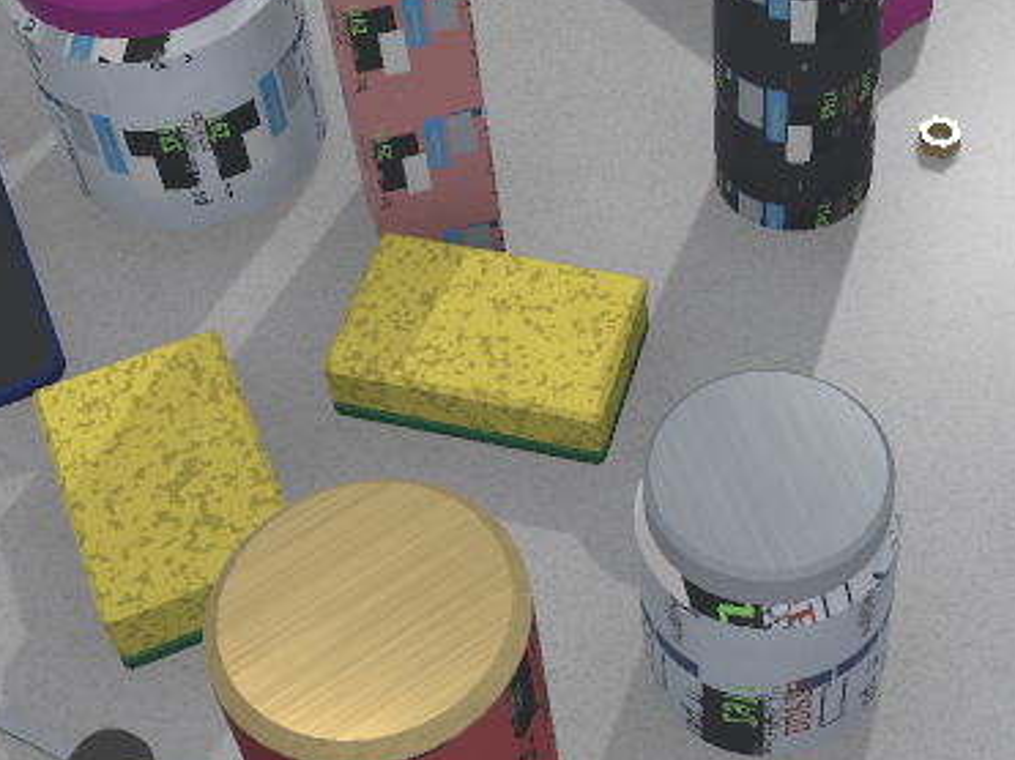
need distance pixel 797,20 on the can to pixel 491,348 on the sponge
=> 13.5 centimetres
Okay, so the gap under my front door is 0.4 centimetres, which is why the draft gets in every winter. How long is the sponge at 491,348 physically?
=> 9 centimetres
